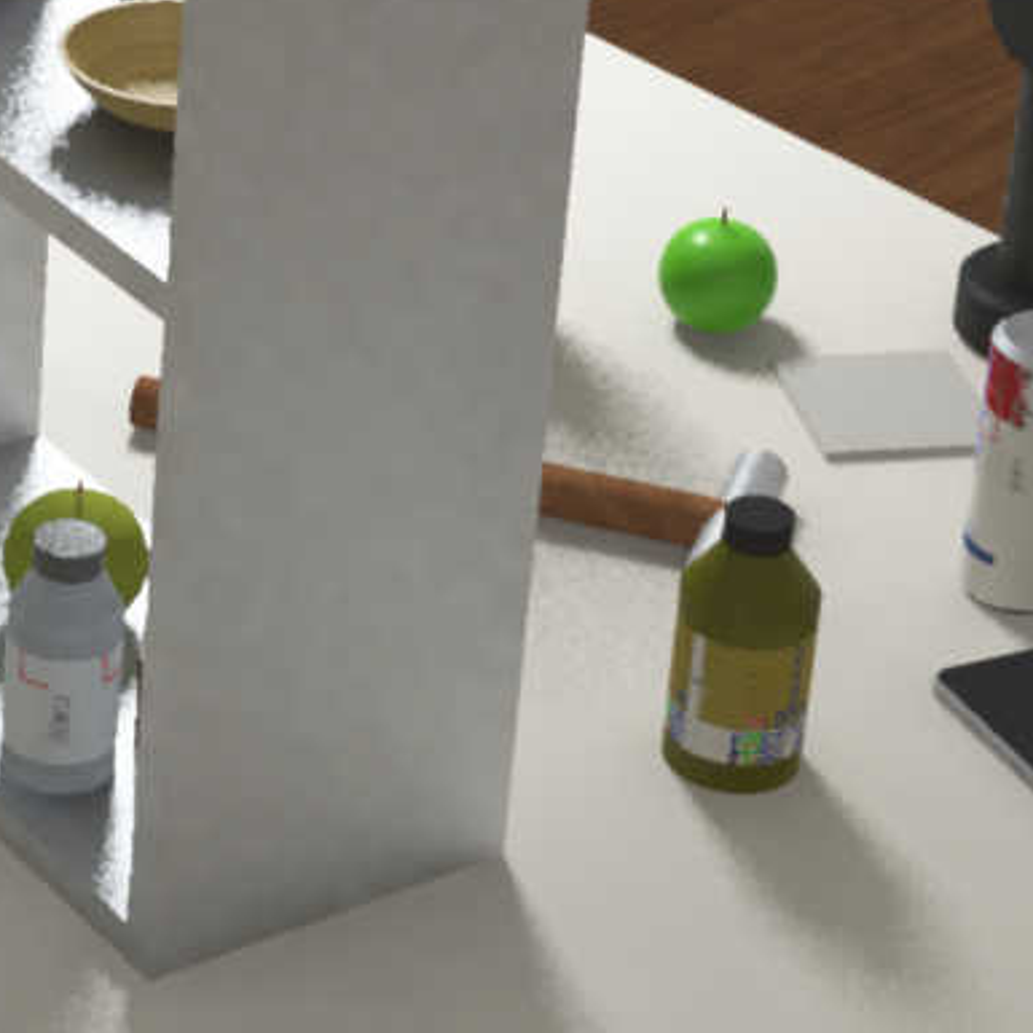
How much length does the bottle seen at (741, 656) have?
About 0.13 m.
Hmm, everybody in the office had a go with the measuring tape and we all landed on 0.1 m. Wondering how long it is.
0.1 m, as you mentioned.
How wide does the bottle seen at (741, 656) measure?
0.05 m wide.
